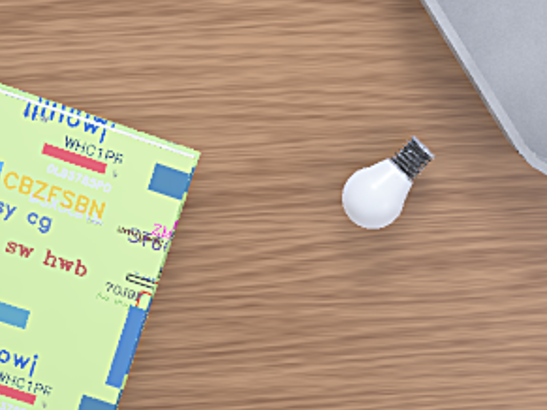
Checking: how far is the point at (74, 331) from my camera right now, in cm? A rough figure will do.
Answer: 42 cm.
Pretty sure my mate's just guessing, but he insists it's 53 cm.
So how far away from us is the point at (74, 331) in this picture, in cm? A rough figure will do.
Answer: 42 cm.
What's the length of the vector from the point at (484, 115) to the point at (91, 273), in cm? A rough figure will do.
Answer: 17 cm.
